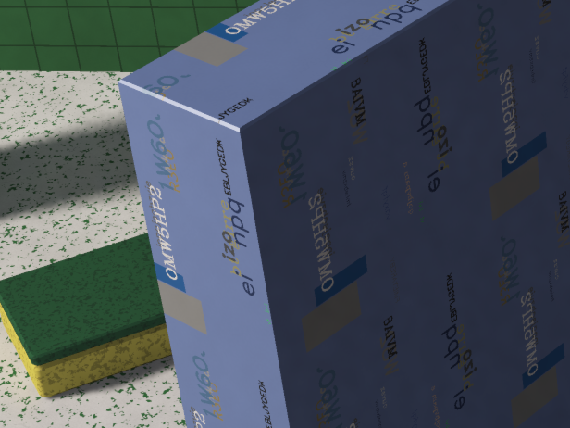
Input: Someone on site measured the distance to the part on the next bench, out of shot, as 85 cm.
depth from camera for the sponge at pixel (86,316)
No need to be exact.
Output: 103 cm
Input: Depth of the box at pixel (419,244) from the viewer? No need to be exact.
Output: 72 cm
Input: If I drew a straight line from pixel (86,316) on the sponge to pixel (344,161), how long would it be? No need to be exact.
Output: 37 cm
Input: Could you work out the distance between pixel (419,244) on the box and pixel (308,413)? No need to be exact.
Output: 7 cm
